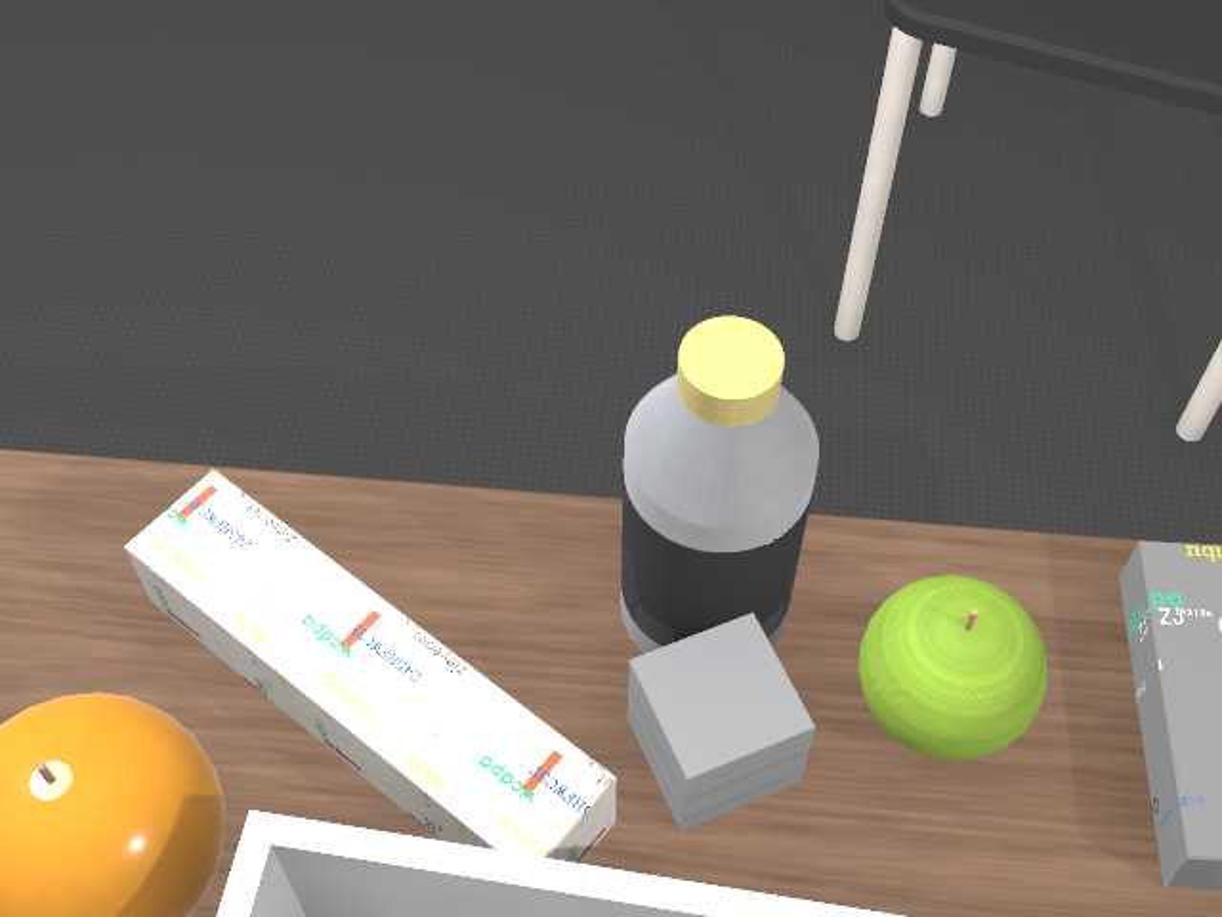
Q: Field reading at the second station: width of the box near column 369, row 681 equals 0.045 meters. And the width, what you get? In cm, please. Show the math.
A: Physical size ≈ 4.5 cm (from the question)
Answer: 4.5 cm
